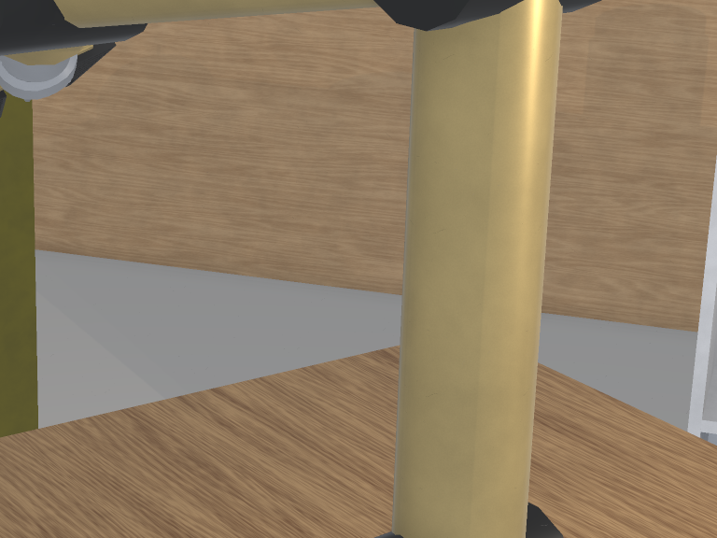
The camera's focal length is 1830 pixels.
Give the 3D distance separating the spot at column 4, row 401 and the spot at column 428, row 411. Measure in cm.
Close to 225.5 centimeters.
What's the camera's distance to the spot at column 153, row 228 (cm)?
435.4 centimeters.
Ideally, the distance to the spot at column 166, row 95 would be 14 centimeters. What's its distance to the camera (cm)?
Approximately 424.5 centimeters.
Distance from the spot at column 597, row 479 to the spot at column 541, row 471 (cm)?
Looks like 5 centimeters.
